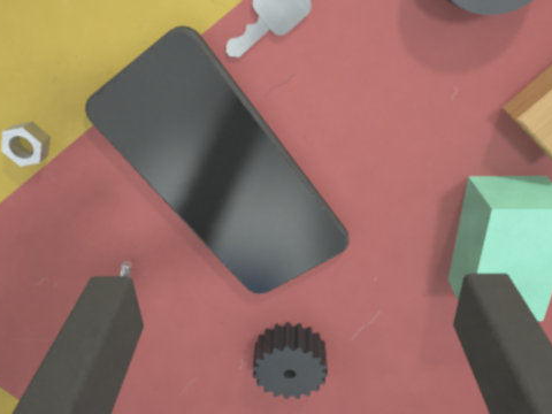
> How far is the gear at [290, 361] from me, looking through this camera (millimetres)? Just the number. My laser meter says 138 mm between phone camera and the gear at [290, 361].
138
